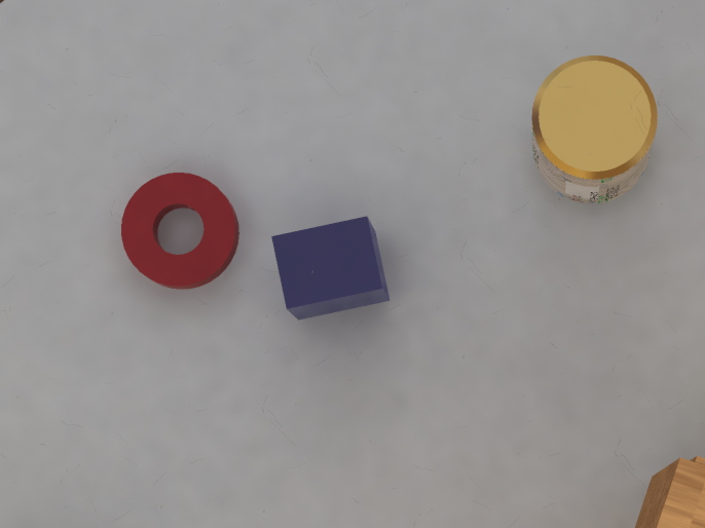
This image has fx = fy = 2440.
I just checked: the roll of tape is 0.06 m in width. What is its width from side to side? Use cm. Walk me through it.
Real size = 6.0 cm (as stated)
There's nothing to calculate: the width is 6.0 cm.
